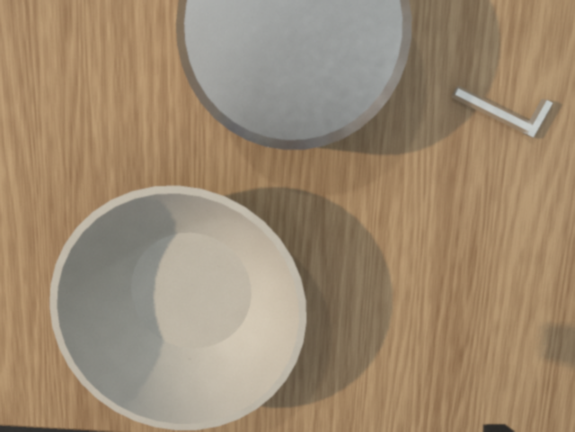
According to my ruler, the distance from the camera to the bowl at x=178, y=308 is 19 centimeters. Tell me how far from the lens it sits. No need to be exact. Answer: 19 centimeters
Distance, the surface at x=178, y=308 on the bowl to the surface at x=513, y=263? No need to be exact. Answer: 12 centimeters
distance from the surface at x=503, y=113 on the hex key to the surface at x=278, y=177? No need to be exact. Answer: 8 centimeters
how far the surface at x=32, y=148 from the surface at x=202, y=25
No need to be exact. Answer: 8 centimeters
